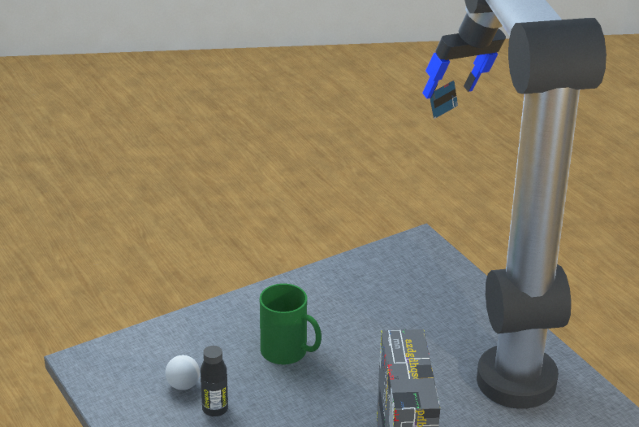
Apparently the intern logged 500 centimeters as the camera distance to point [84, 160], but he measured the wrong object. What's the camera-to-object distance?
399 centimeters.
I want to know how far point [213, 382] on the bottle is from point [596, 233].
191 centimeters.
